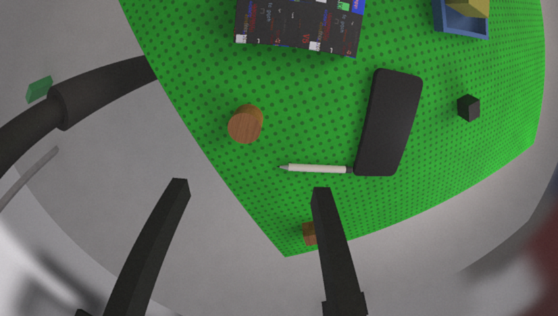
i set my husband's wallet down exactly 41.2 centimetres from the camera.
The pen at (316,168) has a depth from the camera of 27.6 centimetres.
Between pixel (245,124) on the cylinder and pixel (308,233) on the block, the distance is 21.5 centimetres.
